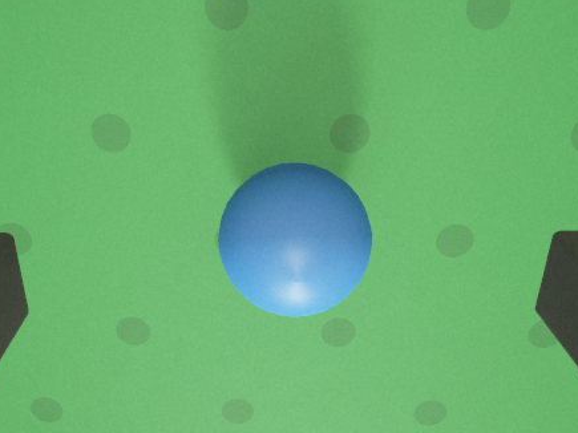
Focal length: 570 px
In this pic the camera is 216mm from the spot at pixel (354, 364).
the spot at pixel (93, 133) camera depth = 176mm
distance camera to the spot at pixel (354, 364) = 216mm
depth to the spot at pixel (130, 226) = 190mm
